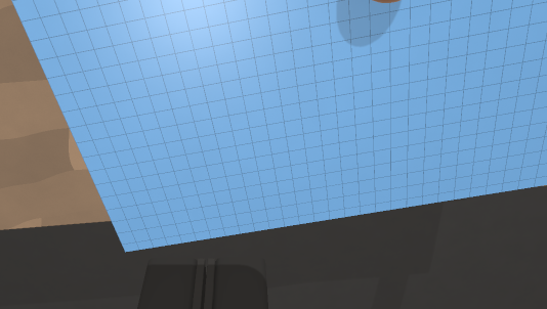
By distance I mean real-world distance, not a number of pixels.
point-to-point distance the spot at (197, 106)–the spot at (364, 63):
5 inches
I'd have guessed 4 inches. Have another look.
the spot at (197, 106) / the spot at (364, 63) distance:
5 inches
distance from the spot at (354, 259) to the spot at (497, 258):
18 inches
